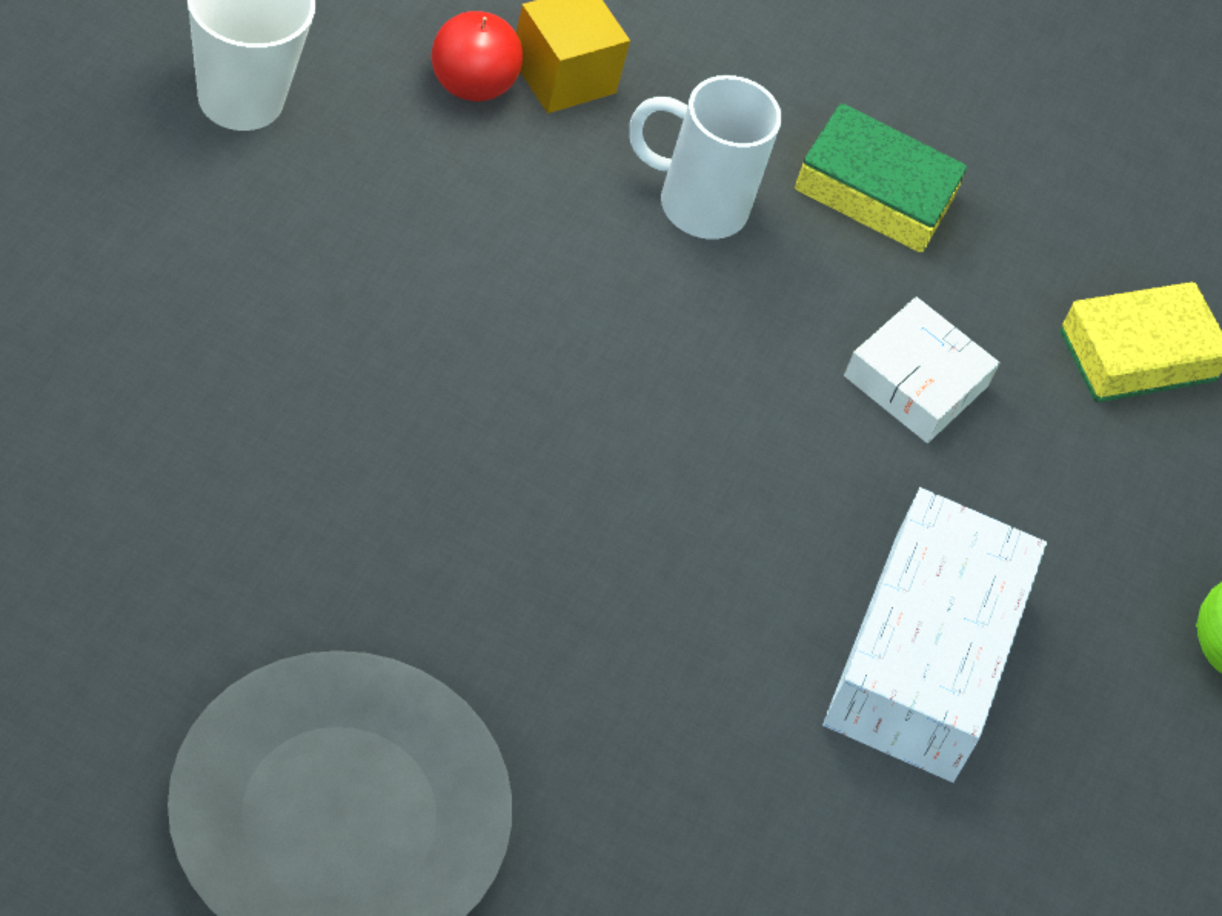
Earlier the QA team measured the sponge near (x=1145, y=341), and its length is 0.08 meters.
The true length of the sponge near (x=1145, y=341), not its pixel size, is 0.08 meters.
